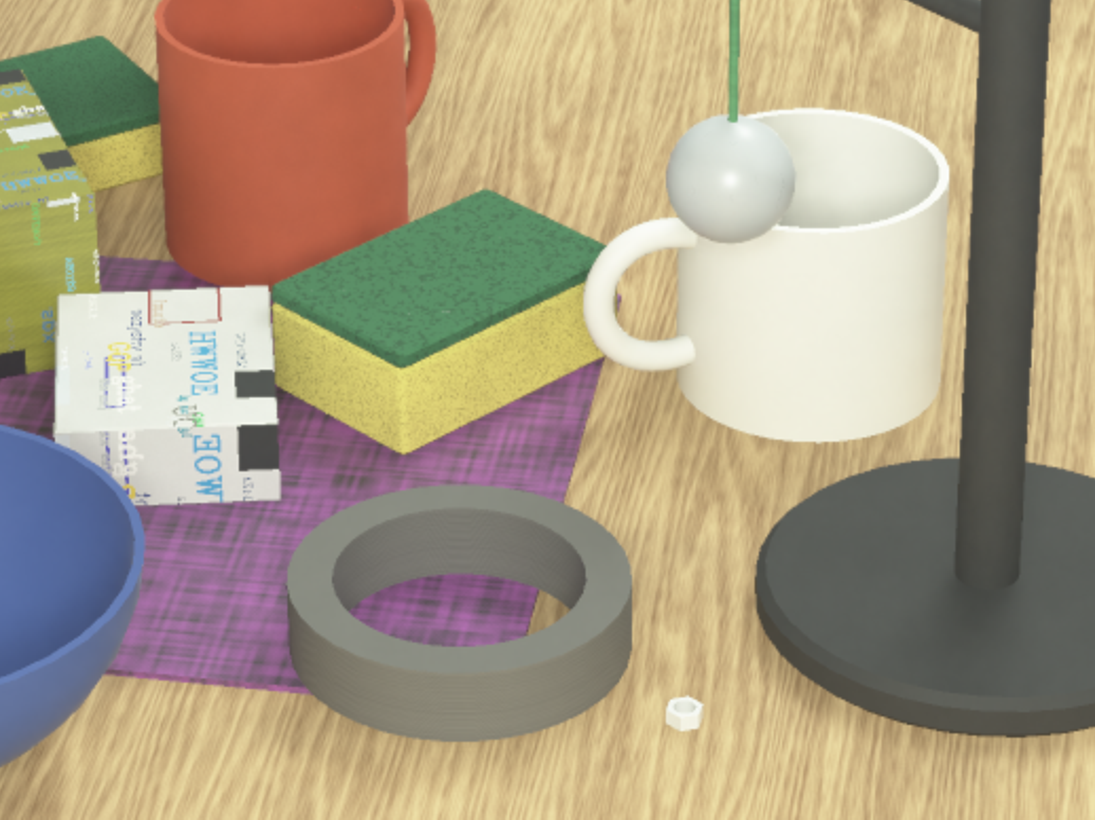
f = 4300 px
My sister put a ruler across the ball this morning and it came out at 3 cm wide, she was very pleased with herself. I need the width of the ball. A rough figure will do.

Using the given value, 3 cm.

